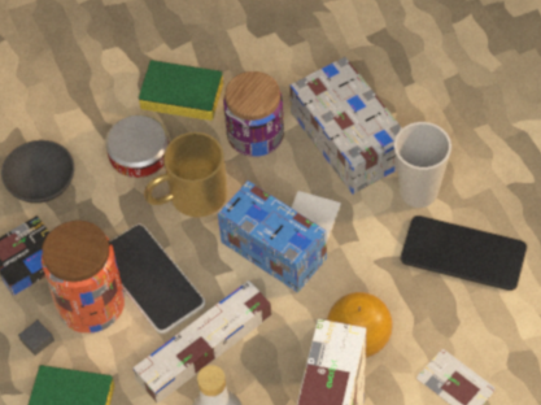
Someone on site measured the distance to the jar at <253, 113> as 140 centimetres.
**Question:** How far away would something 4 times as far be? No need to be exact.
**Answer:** It works out to 560 centimetres.

